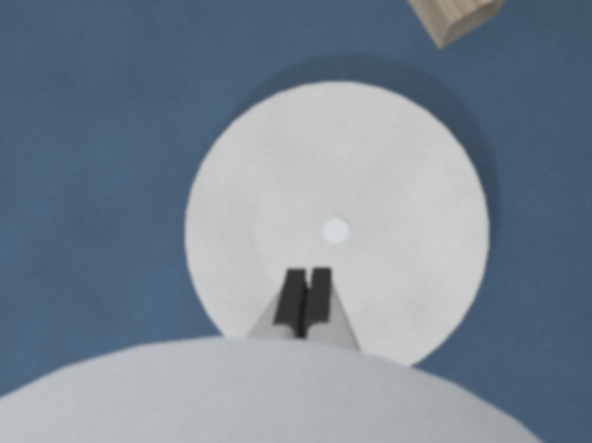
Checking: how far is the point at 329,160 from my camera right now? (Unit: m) Approx. 0.403 m.
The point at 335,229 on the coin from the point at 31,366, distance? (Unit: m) Approx. 0.235 m.
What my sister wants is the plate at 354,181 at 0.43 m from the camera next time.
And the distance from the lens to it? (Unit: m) Approx. 0.401 m.
